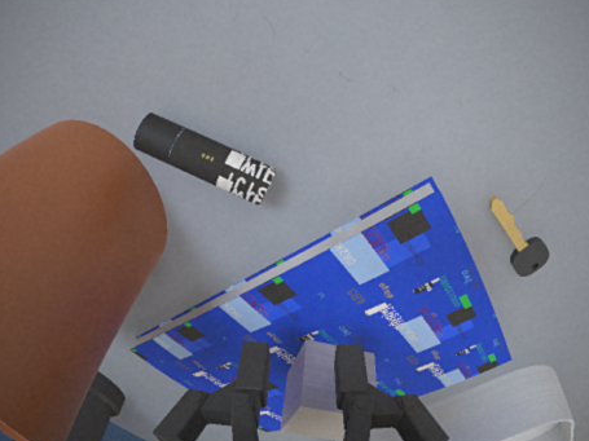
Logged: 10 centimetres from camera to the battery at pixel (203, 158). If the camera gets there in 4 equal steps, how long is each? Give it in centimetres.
Going by the figure you gave, it's 2.5 cm.
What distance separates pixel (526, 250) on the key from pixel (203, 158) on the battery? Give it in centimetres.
13.4 cm
